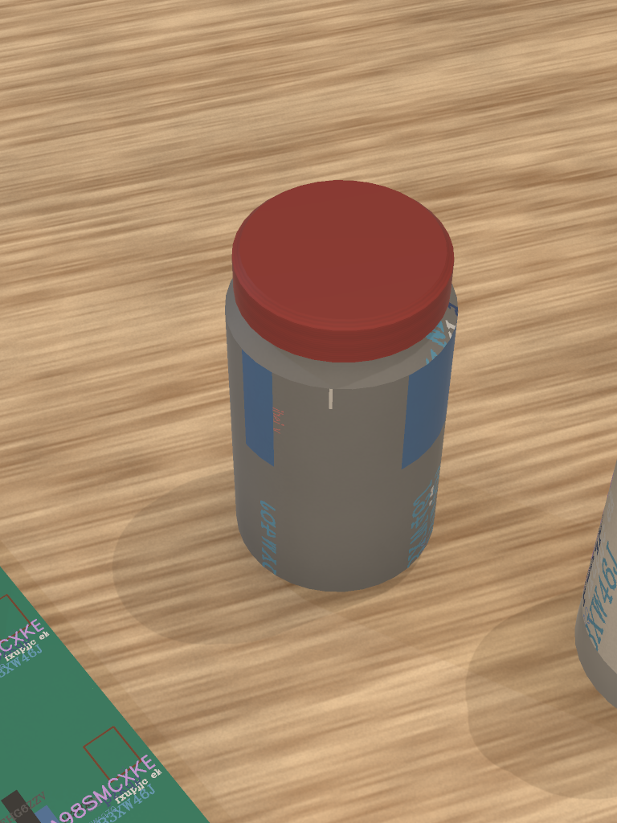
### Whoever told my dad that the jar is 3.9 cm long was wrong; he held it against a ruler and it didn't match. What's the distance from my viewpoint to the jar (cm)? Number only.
35.4

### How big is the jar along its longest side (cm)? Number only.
12.1

